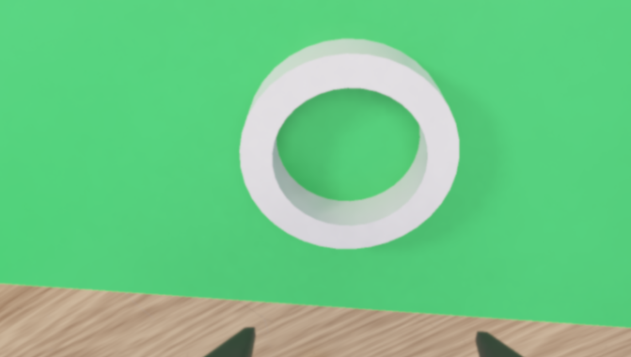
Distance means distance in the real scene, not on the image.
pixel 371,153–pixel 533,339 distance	7 in
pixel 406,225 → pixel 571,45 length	5 in
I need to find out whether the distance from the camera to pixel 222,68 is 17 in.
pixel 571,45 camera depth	10 in
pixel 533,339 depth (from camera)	14 in
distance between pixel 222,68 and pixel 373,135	3 in
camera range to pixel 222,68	10 in
